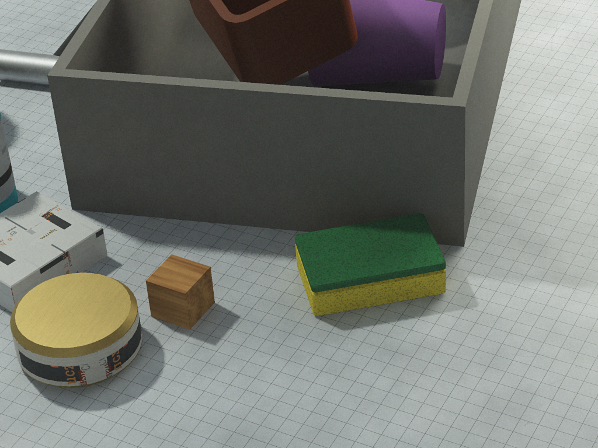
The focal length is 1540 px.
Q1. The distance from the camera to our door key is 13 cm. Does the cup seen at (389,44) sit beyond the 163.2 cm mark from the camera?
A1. no

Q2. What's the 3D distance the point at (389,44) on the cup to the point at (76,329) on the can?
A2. approx. 37.3 cm

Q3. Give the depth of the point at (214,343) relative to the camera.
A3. approx. 104 cm

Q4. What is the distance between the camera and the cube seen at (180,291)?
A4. approx. 103.5 cm

